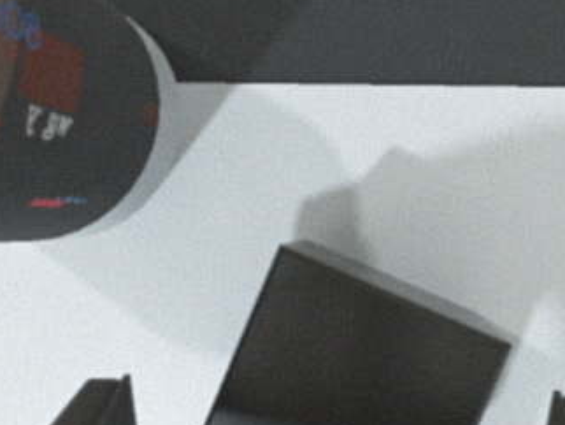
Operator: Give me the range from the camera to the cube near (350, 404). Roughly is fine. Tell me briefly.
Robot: Roughly 11cm.
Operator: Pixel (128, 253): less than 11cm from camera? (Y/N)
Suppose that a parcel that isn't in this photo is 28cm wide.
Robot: N.
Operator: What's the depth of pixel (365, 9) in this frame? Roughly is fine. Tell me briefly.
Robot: 16cm or so.
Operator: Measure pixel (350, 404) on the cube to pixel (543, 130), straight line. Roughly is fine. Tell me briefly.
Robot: The distance is about 8cm.
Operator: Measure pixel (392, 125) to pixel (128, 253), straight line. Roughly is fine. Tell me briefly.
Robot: Around 7cm.
